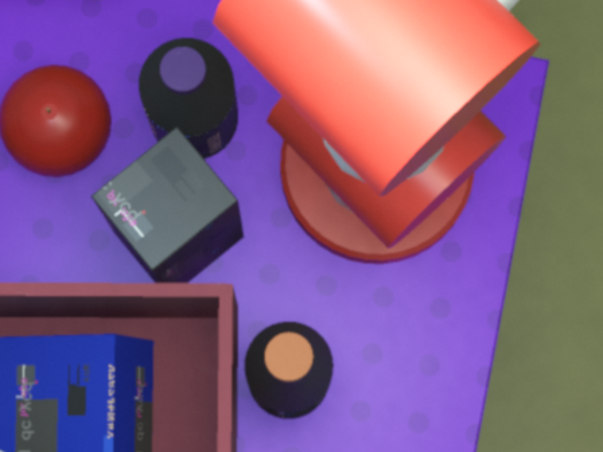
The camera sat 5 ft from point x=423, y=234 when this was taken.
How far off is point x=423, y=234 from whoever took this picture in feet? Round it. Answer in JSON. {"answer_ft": 5}
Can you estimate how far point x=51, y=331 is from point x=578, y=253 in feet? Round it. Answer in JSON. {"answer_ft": 3}
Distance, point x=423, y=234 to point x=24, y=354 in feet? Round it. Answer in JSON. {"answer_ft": 1}
